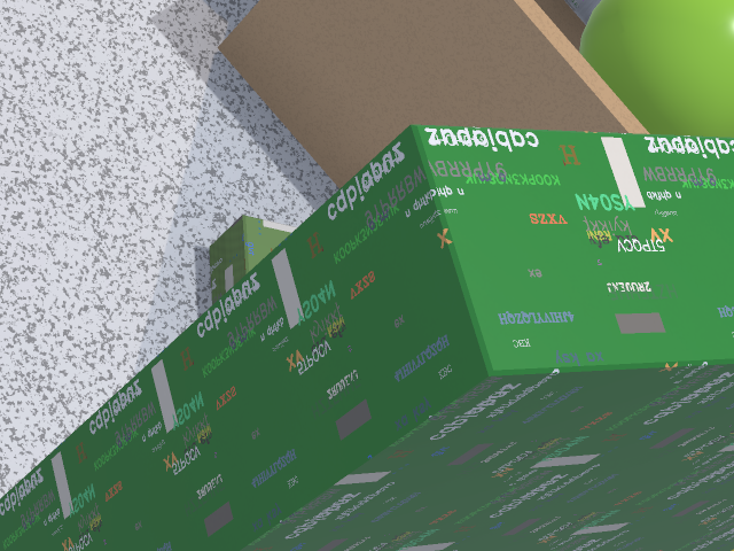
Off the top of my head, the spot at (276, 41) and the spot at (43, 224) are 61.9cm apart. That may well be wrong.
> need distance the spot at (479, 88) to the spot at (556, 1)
18.6cm
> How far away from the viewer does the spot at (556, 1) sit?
85.1cm
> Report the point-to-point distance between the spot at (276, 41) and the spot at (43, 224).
11.7cm
